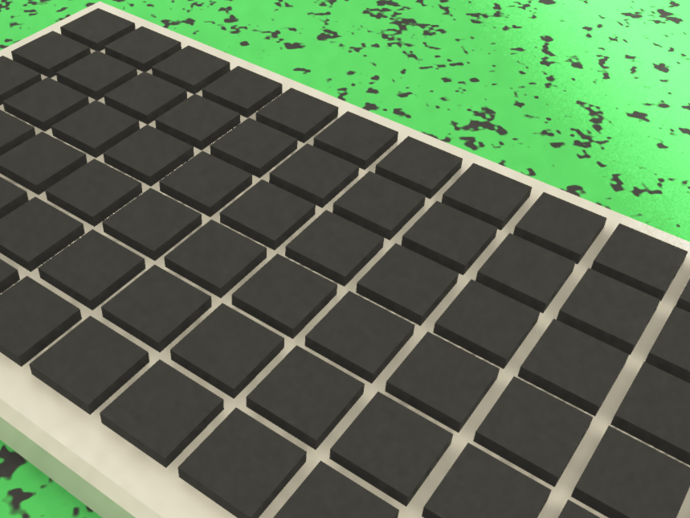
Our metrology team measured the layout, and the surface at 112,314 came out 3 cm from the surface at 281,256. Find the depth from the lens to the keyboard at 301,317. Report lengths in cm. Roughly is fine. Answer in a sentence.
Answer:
The camera is separated from the keyboard at 301,317 by 14 cm.
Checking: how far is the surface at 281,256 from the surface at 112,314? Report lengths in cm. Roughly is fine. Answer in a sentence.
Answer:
A string stretched from the surface at 281,256 to the surface at 112,314 would measure 3 cm.
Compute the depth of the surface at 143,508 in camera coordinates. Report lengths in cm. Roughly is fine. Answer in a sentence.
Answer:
The camera sees the surface at 143,508 at a depth of 11 cm.
